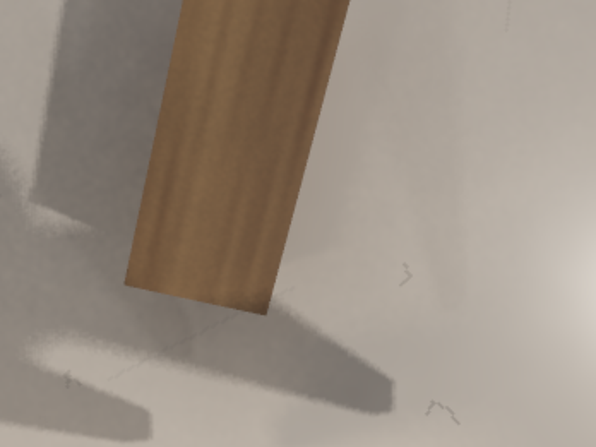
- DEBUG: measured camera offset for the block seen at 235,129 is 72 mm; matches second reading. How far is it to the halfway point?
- 36 mm
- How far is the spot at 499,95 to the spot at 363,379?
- 44 mm
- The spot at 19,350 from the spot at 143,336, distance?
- 17 mm
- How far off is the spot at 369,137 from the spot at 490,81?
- 17 mm
